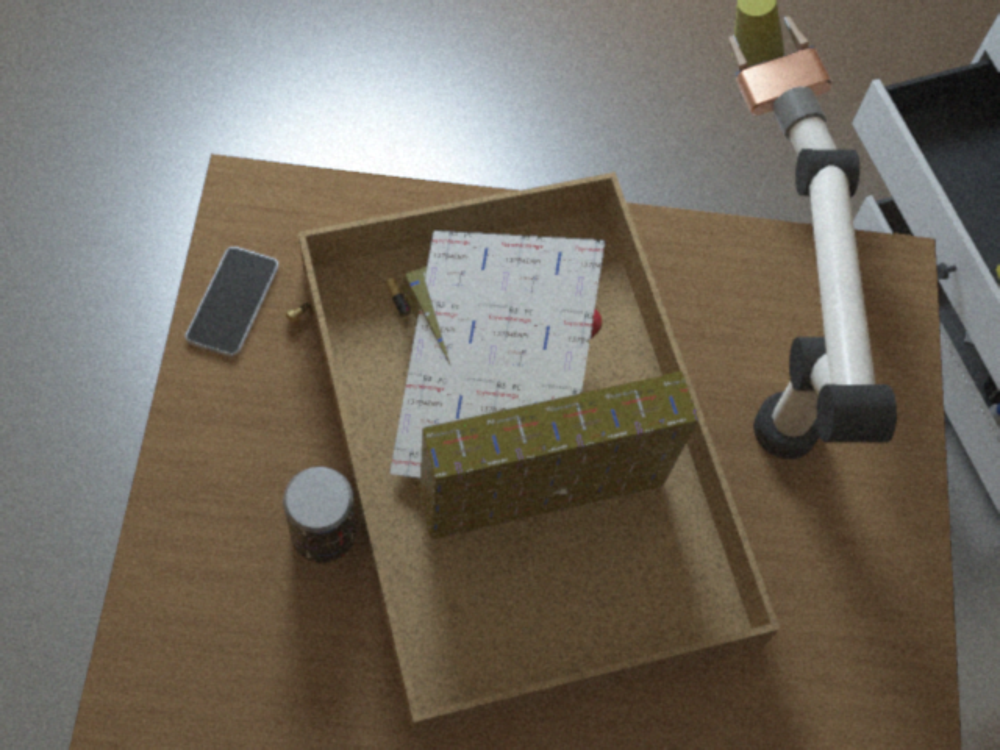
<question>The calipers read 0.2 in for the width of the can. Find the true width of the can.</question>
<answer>0.2 in can't be right. It looks like about 0.2 feet.</answer>
